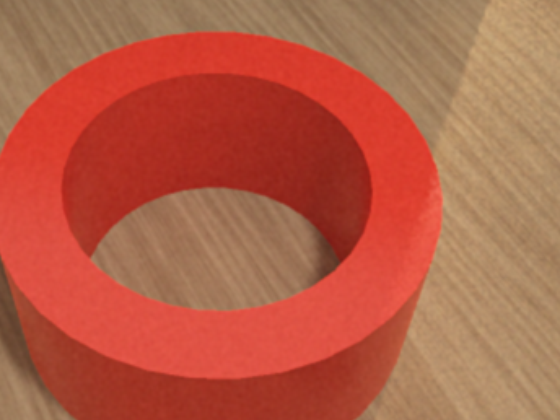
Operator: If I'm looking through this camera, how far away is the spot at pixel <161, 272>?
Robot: around 0.264 m
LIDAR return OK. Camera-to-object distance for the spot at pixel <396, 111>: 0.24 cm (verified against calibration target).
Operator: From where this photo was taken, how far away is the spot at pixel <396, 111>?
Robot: It looks closer to 0.243 m, so I'd double-check that 0.24 cm.
